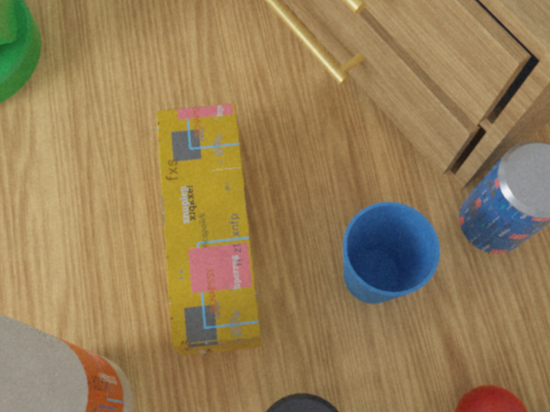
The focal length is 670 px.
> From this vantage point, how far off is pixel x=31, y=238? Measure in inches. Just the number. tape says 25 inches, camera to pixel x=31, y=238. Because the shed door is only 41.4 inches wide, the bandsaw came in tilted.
25
